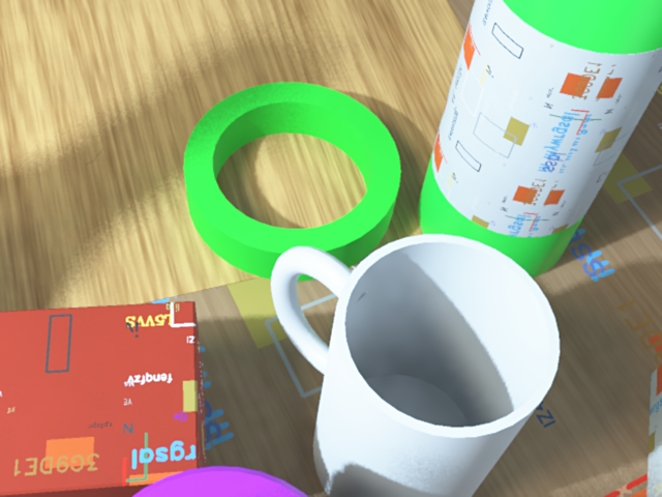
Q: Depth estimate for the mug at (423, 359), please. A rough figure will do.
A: about 36 centimeters
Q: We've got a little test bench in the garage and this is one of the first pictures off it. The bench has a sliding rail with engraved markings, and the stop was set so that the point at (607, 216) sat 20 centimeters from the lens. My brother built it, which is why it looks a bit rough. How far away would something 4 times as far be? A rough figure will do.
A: 80 centimeters
